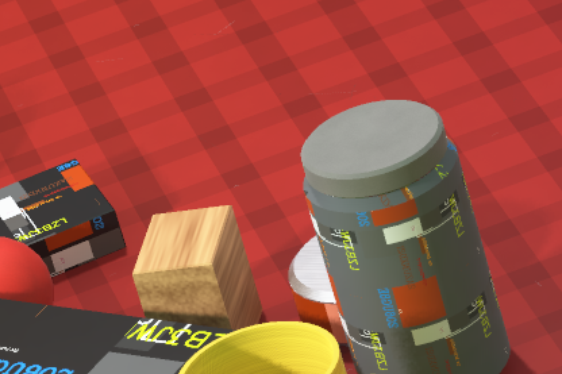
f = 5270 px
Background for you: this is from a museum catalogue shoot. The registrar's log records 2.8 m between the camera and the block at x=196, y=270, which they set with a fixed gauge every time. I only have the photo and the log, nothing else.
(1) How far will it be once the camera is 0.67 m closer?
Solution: Going by the figure you gave, it's 2.13 m.
